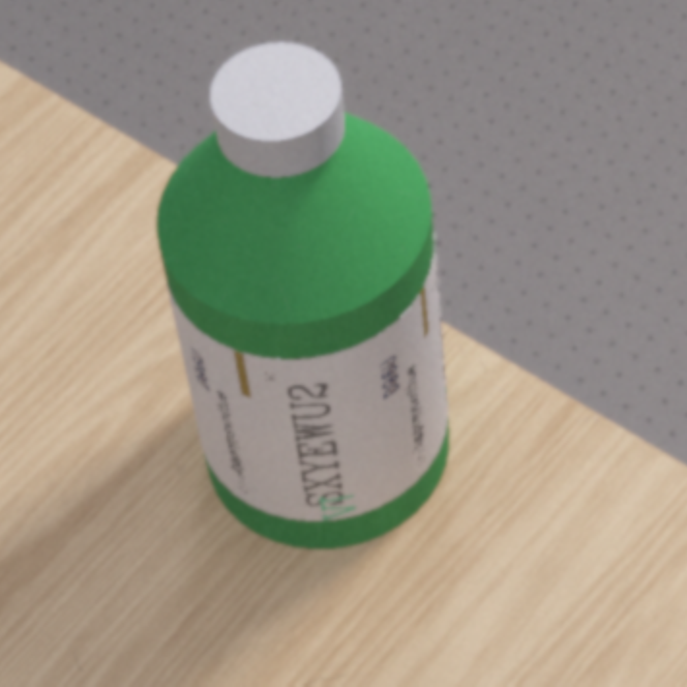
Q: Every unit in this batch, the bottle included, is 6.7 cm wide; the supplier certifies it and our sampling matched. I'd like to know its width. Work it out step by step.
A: Physical size = 6.7 cm (given)
Answer: 6.7 cm
